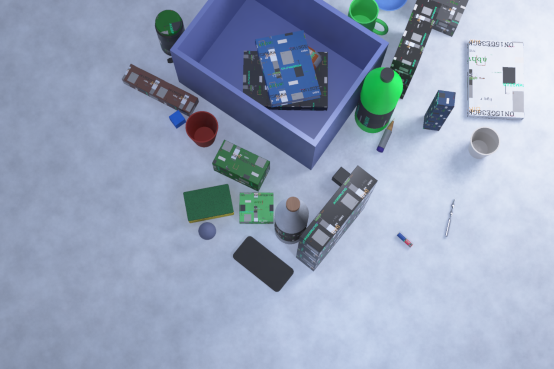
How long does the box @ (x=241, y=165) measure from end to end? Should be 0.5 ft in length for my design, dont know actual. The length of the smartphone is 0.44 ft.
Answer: approximately 0.4 ft
